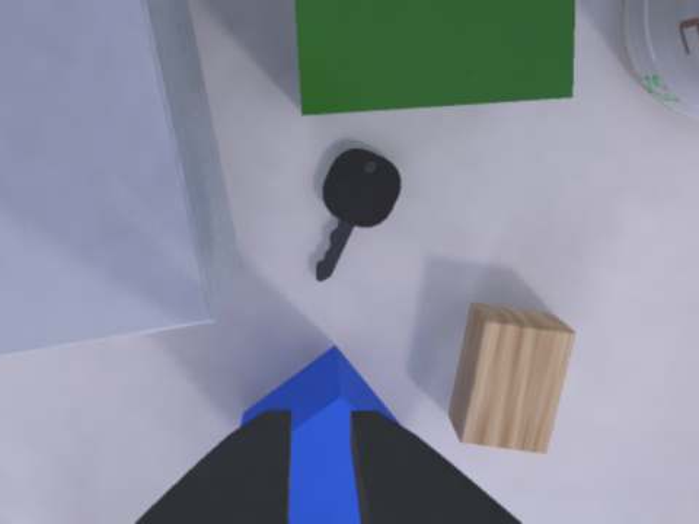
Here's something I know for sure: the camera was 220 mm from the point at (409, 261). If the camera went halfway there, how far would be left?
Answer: 110 mm.
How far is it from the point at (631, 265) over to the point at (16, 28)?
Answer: ~194 mm.
